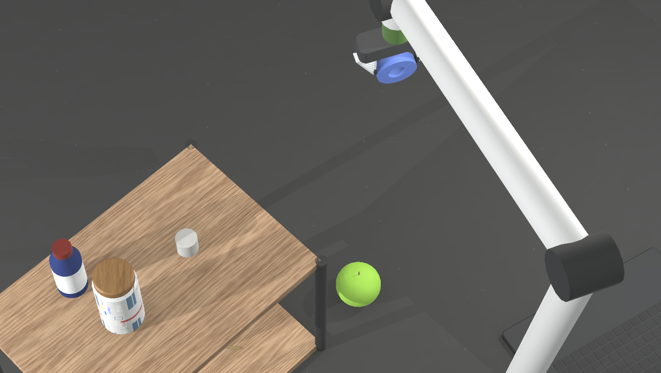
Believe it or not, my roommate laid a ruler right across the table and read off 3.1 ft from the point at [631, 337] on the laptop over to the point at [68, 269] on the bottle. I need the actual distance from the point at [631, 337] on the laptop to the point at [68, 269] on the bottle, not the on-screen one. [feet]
3.1 ft.
